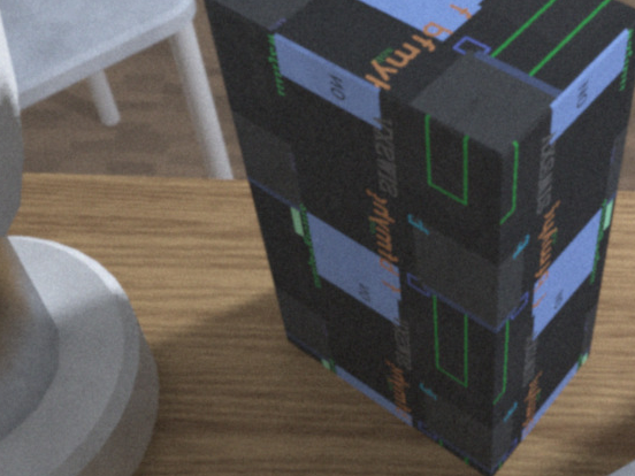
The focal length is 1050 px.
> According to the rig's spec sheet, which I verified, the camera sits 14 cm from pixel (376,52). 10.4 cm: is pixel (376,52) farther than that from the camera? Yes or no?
Yes
